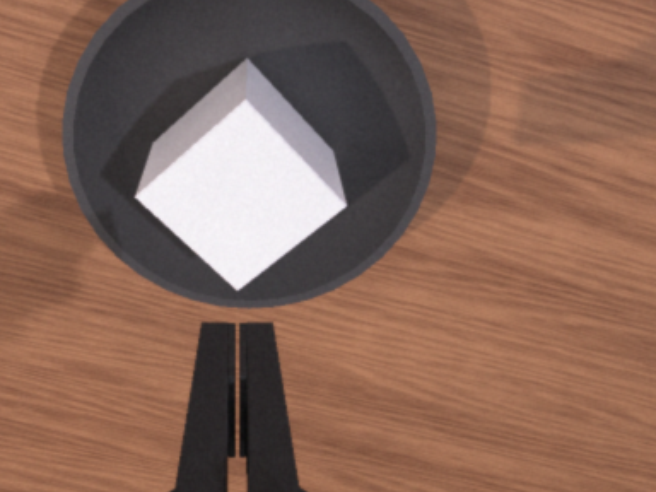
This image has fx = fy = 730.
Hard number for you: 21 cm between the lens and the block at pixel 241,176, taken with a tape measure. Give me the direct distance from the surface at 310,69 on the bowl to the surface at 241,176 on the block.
5.5 cm
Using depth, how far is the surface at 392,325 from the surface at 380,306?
1.1 cm
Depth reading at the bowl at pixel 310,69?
24.4 cm
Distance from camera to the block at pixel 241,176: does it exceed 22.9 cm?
Nope
